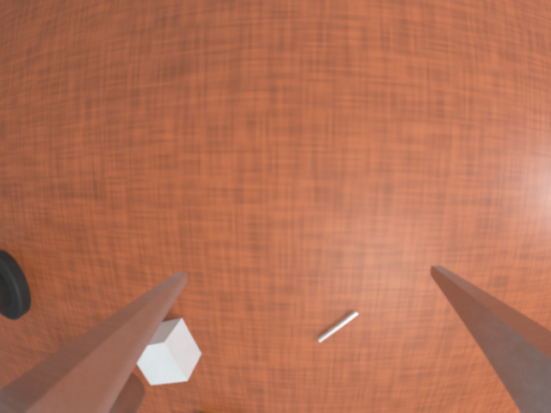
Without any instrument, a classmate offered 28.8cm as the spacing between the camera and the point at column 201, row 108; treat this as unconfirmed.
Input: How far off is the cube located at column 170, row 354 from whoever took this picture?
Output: 24.6cm
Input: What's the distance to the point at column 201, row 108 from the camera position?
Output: 24.7cm
